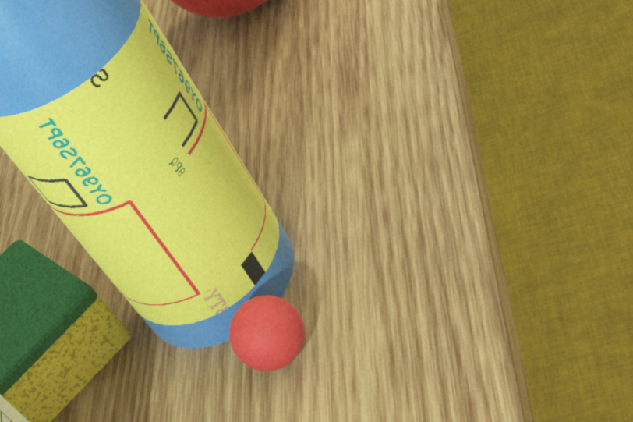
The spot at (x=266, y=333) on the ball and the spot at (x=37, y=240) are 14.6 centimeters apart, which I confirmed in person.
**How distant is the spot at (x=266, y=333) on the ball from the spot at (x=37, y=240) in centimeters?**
14.6 centimeters

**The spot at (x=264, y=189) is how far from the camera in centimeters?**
37.5 centimeters

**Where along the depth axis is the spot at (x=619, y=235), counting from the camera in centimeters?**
111.3 centimeters

